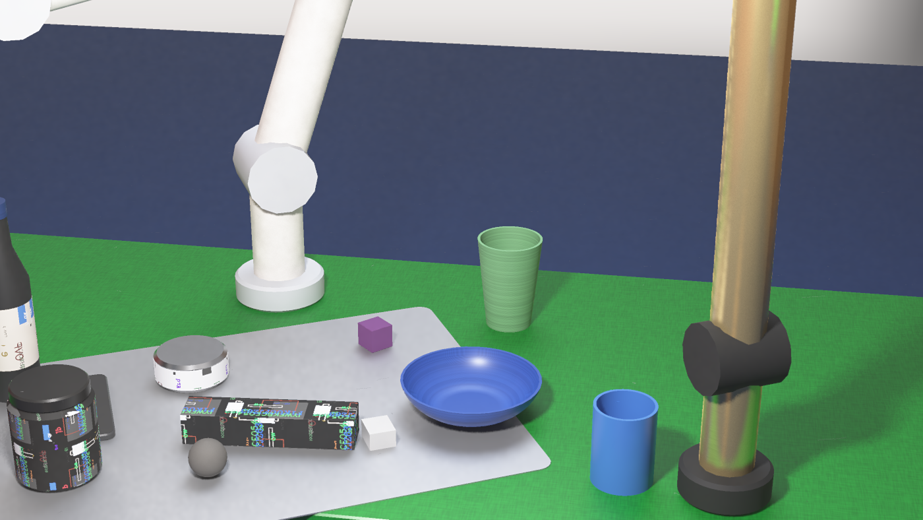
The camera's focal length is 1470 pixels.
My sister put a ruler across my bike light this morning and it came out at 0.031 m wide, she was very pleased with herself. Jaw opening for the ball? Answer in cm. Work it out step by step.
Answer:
Depth ≈ 149.8 cm
Endpoints: (188, 457), (227, 457)
Size in pixels = 227 - 188 = 39 px
True size = depth * size in pixels / focal length = 149.8 * 39 / 1470 = 4.0 cm
